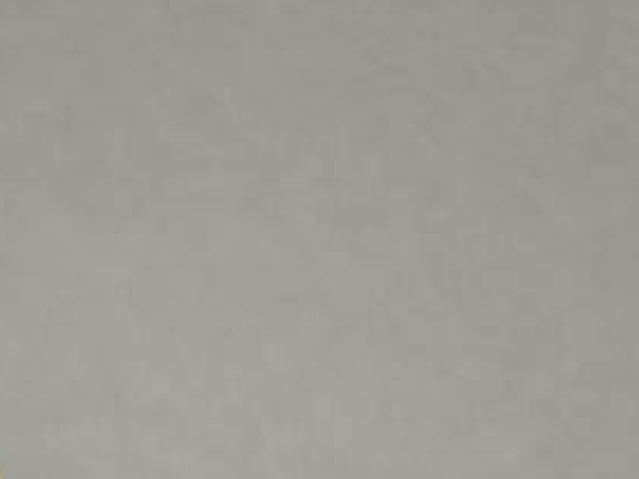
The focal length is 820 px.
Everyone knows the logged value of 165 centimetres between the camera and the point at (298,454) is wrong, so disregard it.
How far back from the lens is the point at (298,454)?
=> approx. 139 centimetres
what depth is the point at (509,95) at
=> approx. 215 centimetres
